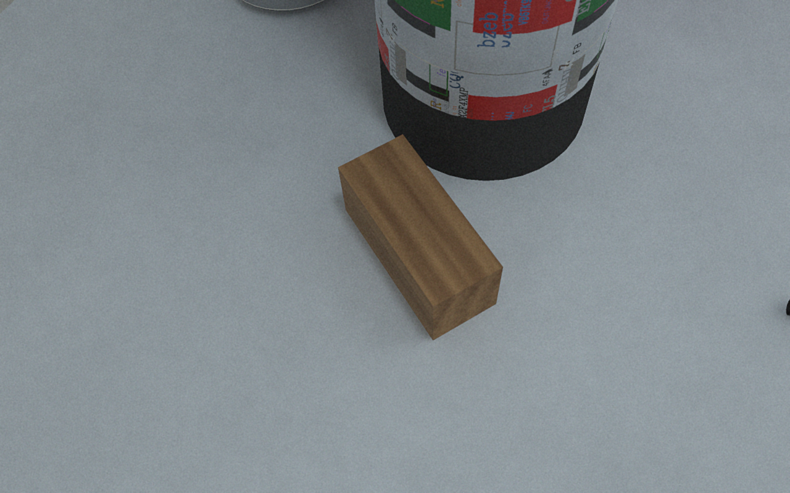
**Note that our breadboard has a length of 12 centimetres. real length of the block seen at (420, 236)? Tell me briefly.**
The overall length of the block seen at (420, 236) works out to 7 centimetres.

